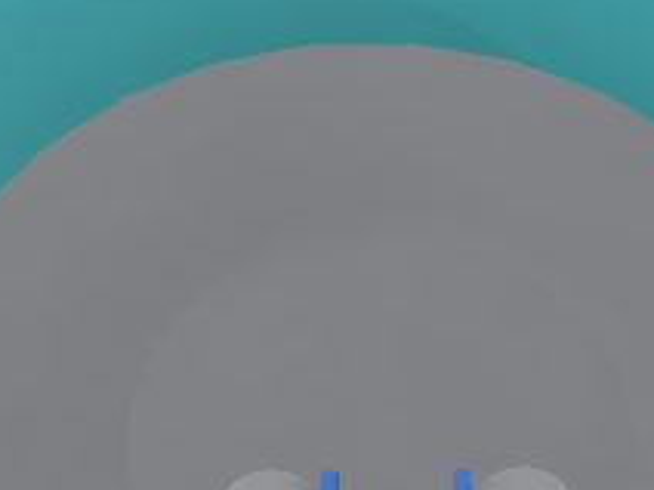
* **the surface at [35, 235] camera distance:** 248mm
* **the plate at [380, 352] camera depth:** 270mm
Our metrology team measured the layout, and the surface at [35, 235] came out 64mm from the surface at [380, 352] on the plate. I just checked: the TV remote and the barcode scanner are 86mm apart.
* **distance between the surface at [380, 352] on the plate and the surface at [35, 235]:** 64mm
